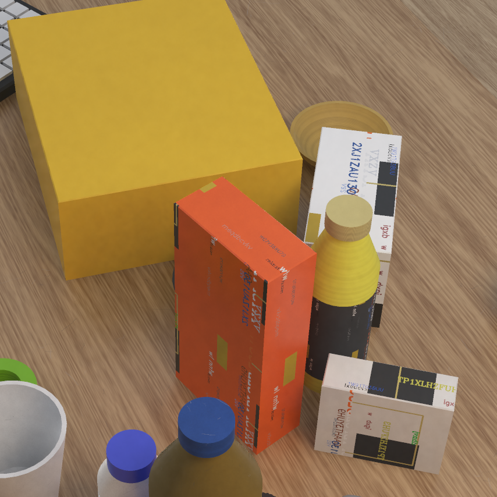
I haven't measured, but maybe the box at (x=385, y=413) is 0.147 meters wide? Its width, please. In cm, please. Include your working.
Distance ≈ 83.6 cm
Edge pixels: (320, 400), (450, 426)
Apparent span = √((450 − 320)² + (426 − 400)²) = 133 px
Focal length ≈ 1280 px
Actual span = distance × apparent span ÷ focal length = 83.6 × 133 ÷ 1280 = 8.7 cm
